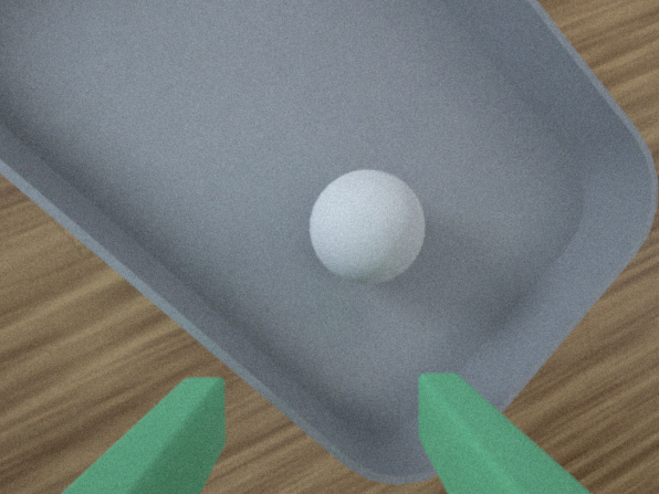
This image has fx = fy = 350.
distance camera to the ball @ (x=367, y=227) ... 0.11 m
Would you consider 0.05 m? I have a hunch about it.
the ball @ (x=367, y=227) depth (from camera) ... 0.11 m
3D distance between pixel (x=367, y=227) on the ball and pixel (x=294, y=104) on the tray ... 0.07 m
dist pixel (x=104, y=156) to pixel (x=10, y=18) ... 0.06 m
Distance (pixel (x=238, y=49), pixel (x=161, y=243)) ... 0.08 m
